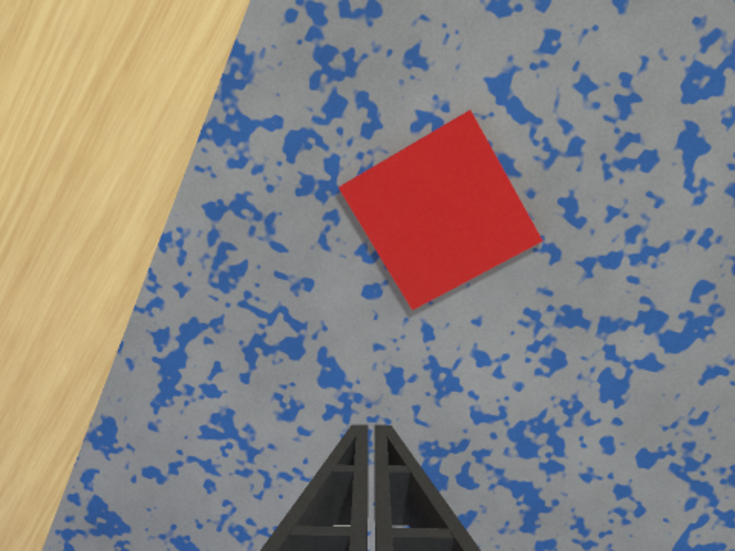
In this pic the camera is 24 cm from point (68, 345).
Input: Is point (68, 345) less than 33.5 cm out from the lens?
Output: Yes.
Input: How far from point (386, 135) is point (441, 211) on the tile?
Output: ~2.6 cm.
